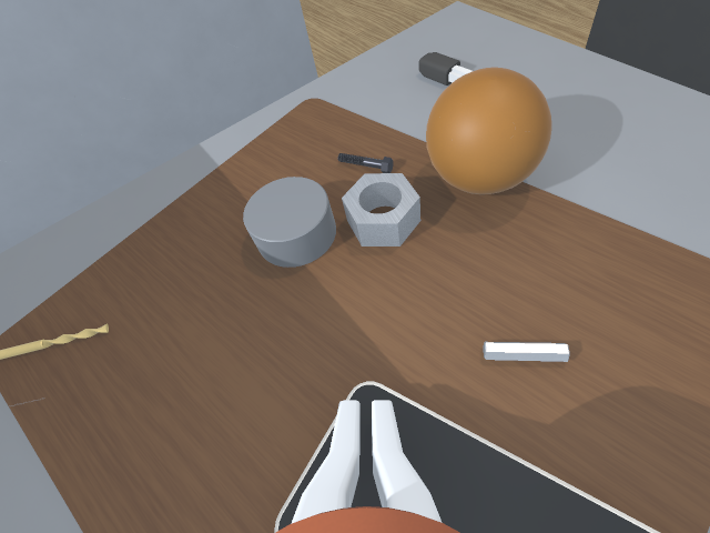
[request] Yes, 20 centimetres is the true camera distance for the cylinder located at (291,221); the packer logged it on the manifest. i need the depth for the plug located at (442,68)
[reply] 27.3 centimetres
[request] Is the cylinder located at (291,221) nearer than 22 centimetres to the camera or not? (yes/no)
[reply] yes
